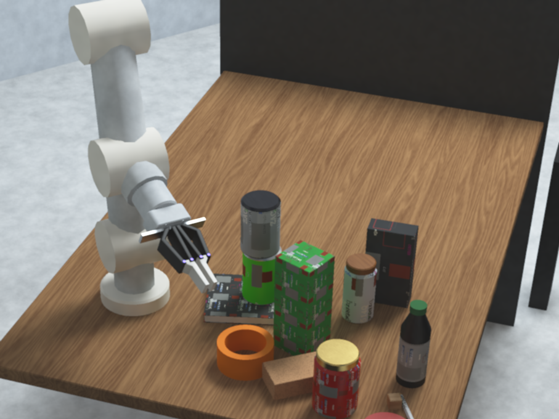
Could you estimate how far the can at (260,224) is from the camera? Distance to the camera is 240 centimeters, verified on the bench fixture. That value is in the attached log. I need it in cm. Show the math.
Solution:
Depth ~ 240.0 cm (as stated)
No estimate is needed, so the answer is 240.0 cm.
